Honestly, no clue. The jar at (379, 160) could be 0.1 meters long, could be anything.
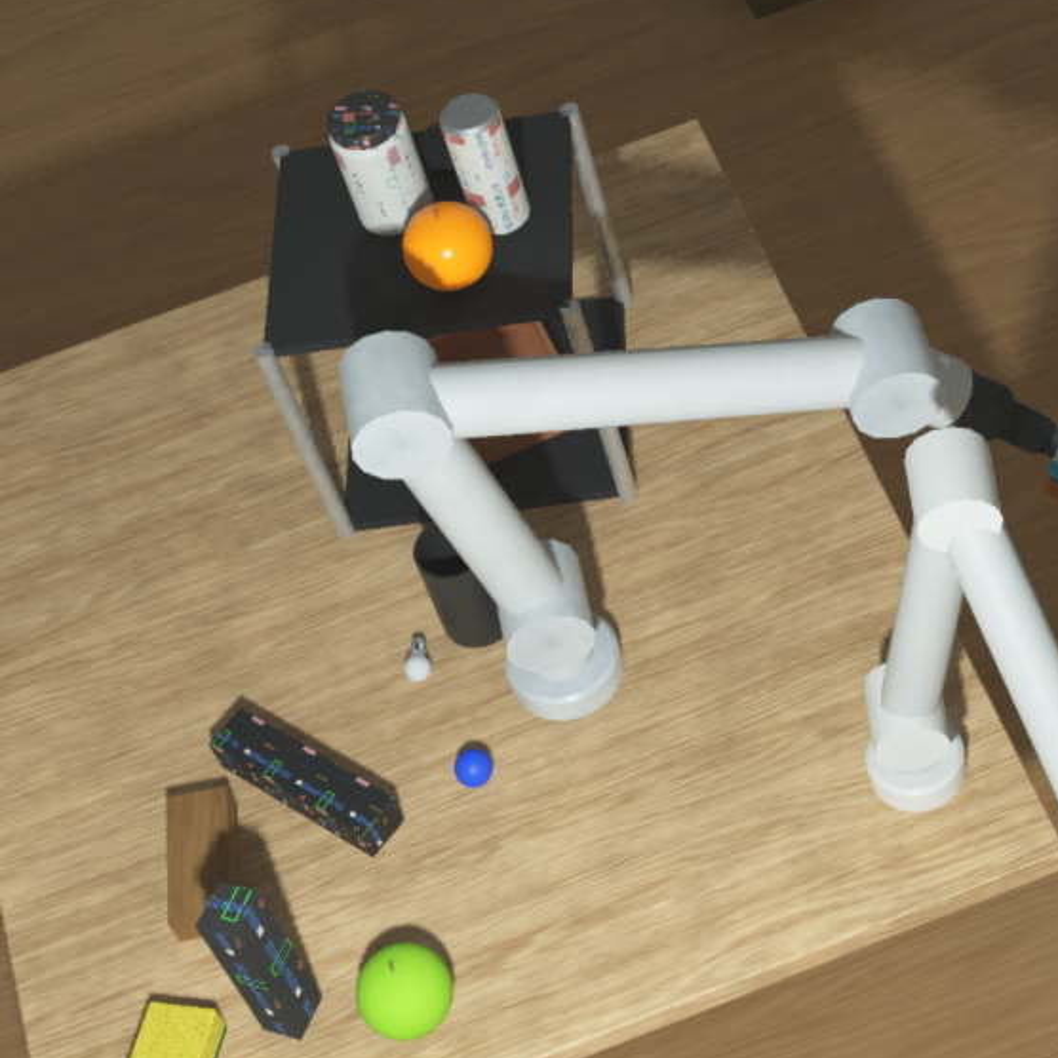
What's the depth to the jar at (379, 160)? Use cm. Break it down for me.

True size ~ 13.1 cm
Edges: (353, 93), (405, 228)
Apparent size = sqrt((405 - 353)**2 + (228 - 93)**2) = 145 px
Focal length ~ 2670 px
Distance = focal length * true size / apparent size = 2670 * 13.1 / 145 = 241.2 cm
